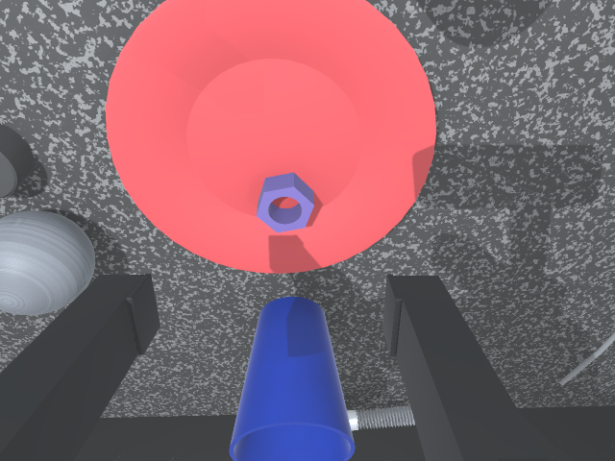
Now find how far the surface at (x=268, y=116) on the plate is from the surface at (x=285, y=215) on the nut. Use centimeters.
6.5 cm

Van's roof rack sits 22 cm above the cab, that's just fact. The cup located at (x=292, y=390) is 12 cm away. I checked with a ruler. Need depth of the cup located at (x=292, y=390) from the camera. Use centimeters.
12 cm

